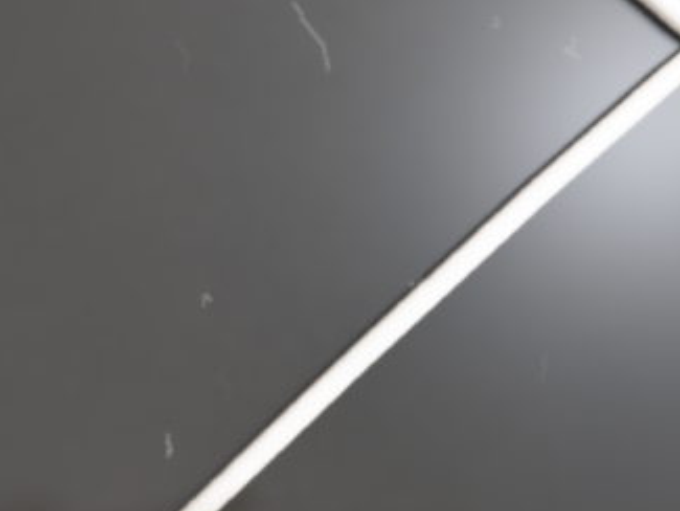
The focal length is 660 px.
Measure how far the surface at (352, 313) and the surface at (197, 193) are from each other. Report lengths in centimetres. 5.2 centimetres
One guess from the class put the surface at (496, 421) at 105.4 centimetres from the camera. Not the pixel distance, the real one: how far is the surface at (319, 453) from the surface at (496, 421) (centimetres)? 5 centimetres
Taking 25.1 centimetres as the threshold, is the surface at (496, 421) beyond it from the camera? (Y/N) N
